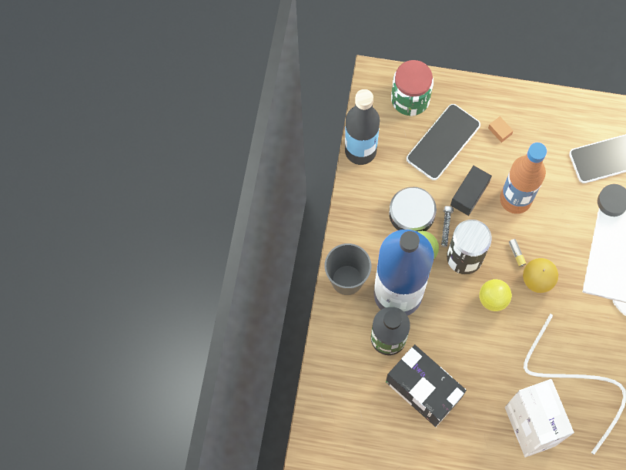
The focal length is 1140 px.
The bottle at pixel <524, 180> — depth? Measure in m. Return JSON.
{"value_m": 1.94}
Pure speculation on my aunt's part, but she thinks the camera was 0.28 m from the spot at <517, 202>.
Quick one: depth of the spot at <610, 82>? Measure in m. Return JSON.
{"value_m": 3.13}
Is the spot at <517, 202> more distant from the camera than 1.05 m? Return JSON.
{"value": true}
